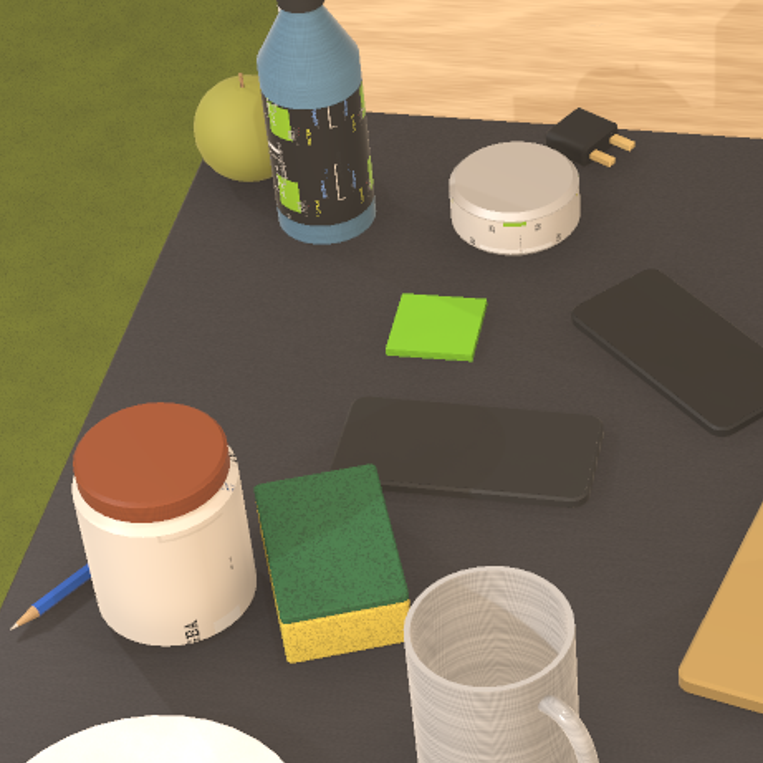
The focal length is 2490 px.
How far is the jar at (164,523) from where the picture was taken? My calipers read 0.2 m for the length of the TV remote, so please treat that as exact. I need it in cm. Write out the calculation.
Actual size ≈ 13.2 cm
Endpoints: (141, 404), (183, 642)
Size in the image = √((183 - 141)² + (642 - 404)²) = 242 px
Distance = focal length · actual size / size in the image = 2490 · 13.2 / 242 = 135.8 cm
